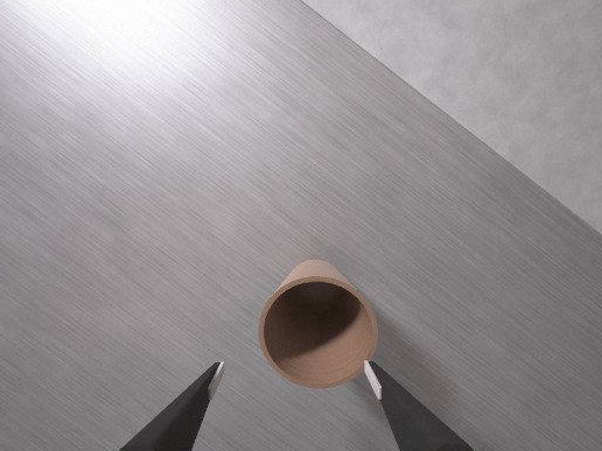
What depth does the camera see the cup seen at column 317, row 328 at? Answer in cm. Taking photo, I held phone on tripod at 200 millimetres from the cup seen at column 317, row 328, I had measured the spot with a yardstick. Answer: 20 cm from the camera.
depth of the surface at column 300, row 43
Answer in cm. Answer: The camera is 19.8 cm from the surface at column 300, row 43.
